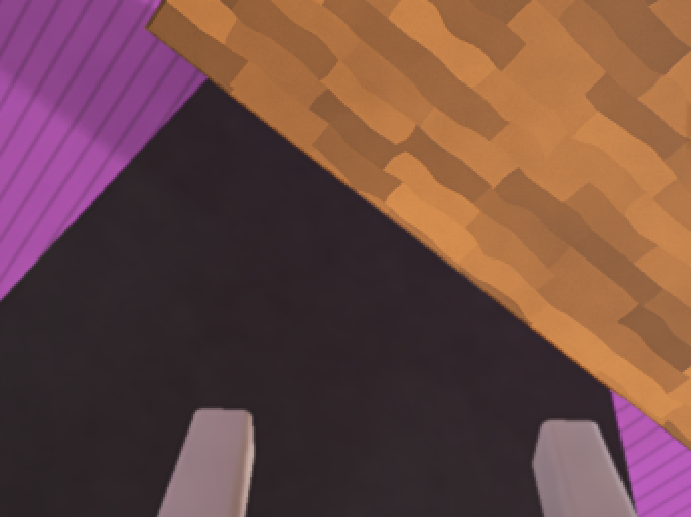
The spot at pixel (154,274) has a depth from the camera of 74.7 cm.
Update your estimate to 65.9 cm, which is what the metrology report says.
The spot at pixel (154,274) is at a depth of 65.9 cm.
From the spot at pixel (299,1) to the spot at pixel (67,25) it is 92.8 cm.
